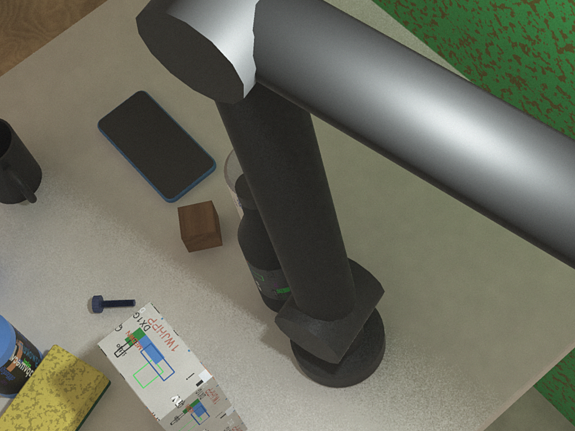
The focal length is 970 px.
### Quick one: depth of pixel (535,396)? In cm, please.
189.1 cm

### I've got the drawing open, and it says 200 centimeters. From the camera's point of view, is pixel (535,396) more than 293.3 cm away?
No

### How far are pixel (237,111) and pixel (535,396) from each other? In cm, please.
154 cm

